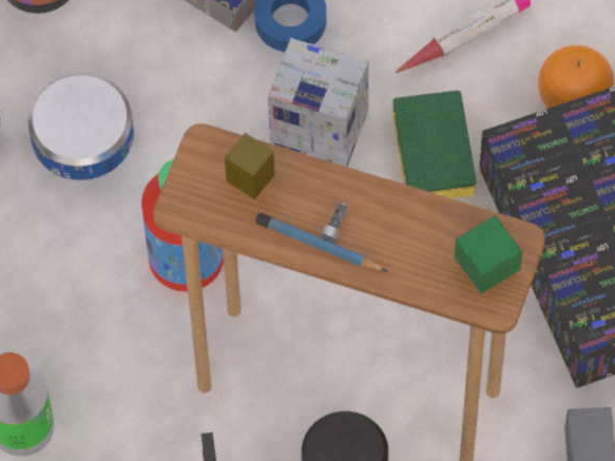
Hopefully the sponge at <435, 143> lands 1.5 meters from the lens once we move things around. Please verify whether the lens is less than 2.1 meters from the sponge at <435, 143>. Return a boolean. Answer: False
